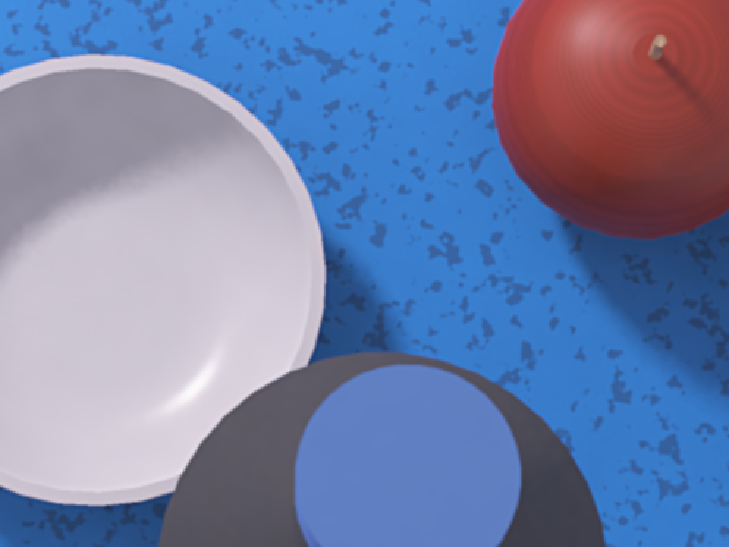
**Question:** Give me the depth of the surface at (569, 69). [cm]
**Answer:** 70.1

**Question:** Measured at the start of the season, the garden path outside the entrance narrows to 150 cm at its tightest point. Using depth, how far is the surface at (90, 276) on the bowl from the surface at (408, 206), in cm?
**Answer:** 7.5

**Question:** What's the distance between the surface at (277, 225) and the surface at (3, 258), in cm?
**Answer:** 6.4

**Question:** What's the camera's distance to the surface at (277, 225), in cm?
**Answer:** 73.4

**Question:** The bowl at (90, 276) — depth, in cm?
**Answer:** 74.2

